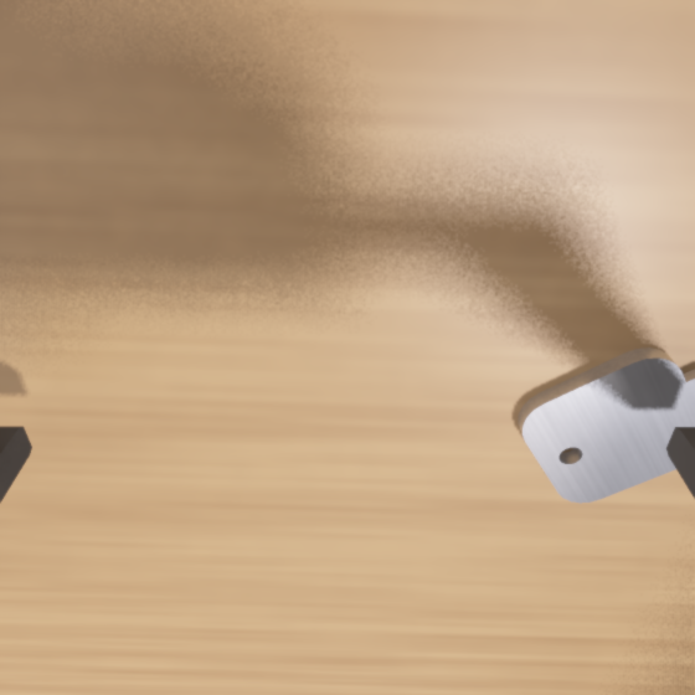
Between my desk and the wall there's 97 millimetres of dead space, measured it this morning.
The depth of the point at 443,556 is 119 millimetres.
